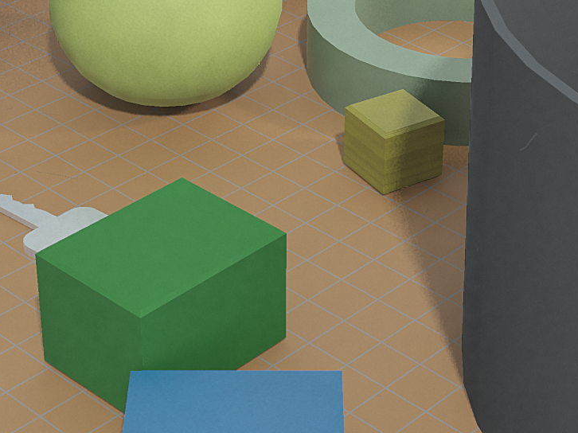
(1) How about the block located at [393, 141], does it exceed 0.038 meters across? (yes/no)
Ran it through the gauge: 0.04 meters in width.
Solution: Yes.
